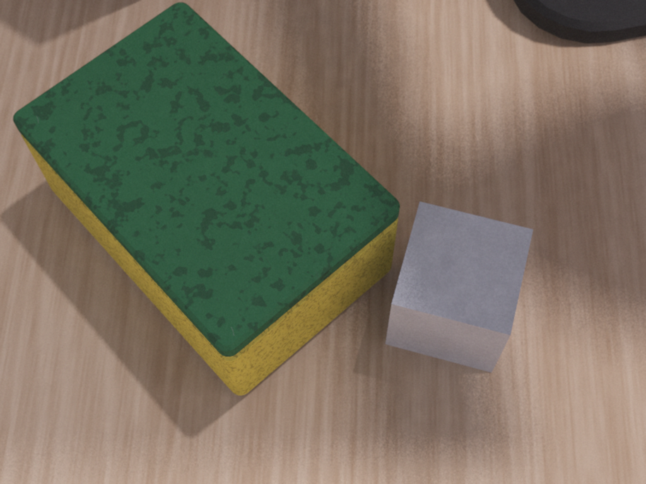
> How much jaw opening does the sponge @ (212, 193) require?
2.6 inches
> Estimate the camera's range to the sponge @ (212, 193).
9.1 inches
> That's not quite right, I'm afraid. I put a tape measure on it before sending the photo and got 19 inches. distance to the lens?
19 inches
